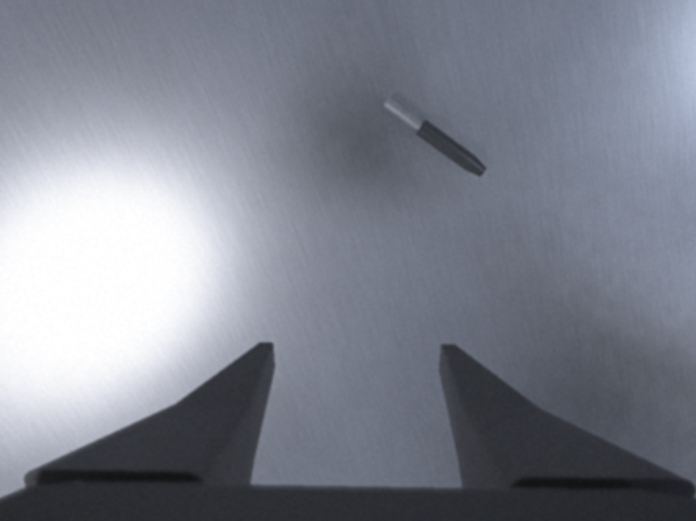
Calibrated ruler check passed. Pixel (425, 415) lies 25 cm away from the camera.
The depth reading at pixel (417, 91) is 19.3 cm.
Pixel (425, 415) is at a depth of 25 cm.
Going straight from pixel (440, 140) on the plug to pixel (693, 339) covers 15.5 cm.
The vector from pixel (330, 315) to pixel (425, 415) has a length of 7.3 cm.
